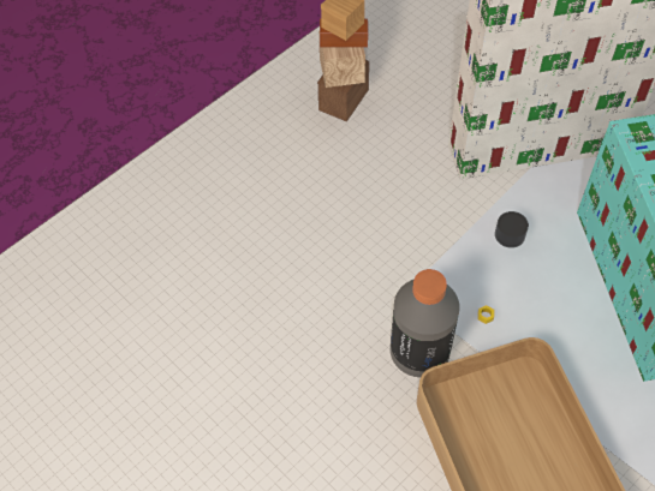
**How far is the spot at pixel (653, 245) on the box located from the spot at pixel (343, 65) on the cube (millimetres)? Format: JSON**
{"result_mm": 400}

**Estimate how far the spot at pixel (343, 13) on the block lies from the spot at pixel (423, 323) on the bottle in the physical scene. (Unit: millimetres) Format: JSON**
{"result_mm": 359}

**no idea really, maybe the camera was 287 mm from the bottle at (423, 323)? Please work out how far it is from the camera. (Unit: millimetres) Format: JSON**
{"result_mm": 875}

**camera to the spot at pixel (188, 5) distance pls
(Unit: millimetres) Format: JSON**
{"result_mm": 2145}

